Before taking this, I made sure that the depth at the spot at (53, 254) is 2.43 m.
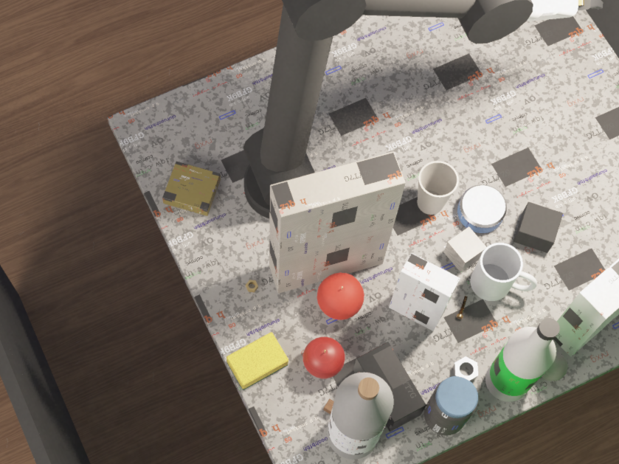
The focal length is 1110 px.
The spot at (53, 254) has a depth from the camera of 2.43 m.
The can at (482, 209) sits 1.82 m from the camera.
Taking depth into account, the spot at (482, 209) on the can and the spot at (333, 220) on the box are 0.35 m apart.
